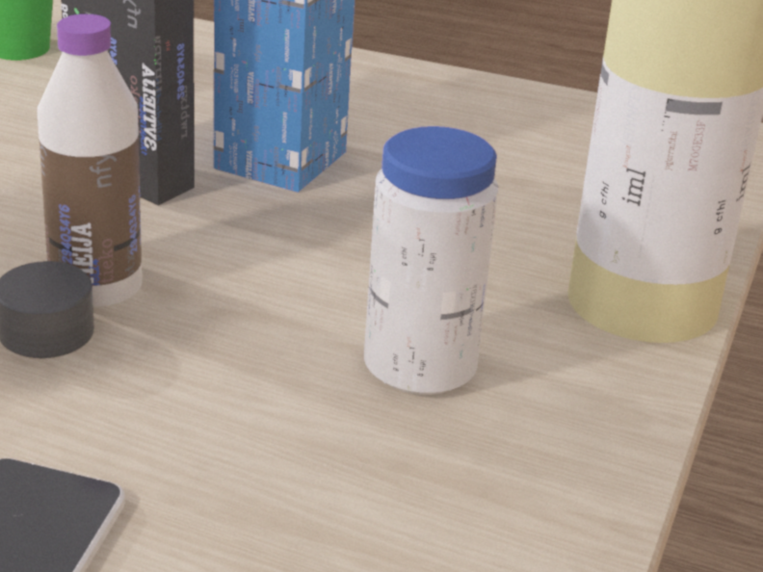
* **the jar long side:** 14.6 centimeters
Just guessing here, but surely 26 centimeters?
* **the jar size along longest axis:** 14.6 centimeters
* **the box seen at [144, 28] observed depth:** 90.3 centimeters
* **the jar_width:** 6.1 centimeters
